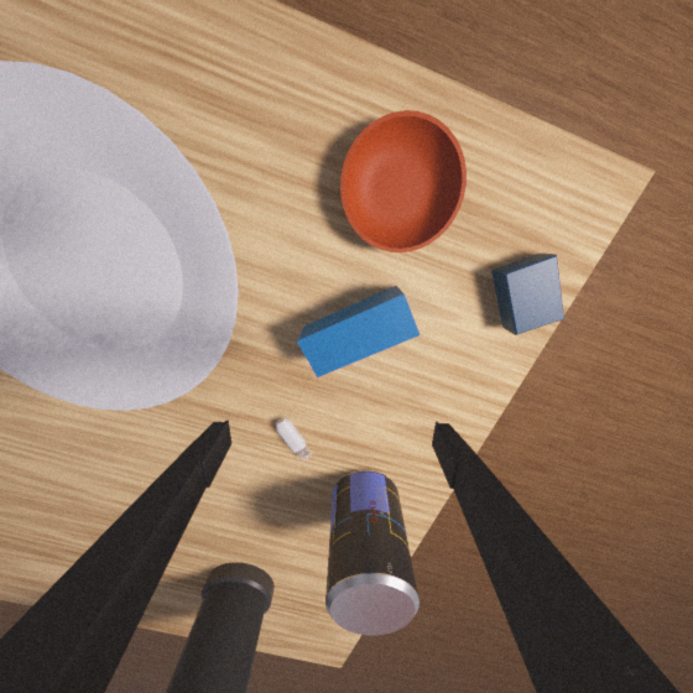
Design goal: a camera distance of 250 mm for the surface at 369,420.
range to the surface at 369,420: 291 mm
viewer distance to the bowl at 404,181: 212 mm
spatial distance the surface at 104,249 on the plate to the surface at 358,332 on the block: 215 mm
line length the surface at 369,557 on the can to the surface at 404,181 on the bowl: 288 mm
